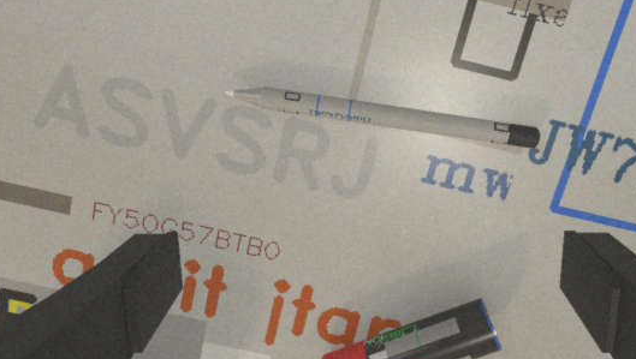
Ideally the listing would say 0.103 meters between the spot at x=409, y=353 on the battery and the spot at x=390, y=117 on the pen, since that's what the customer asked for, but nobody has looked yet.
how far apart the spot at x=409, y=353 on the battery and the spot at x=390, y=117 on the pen 0.093 meters
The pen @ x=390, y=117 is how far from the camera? 0.206 meters
